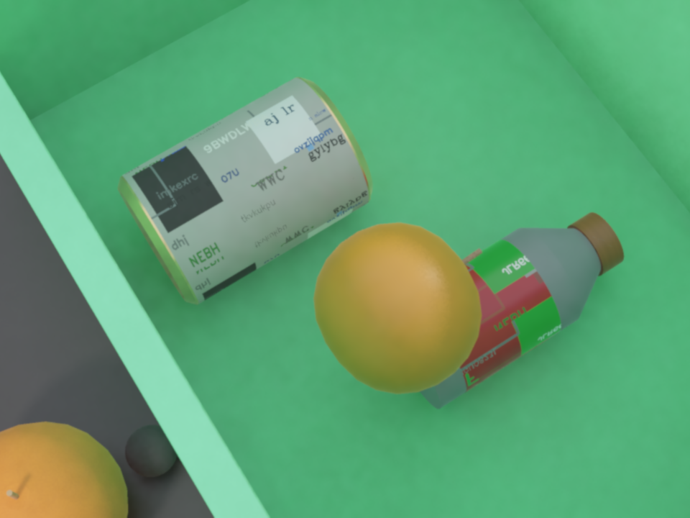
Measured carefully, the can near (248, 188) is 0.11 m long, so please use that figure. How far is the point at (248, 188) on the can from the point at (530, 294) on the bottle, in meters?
0.142

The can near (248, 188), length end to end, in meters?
0.11

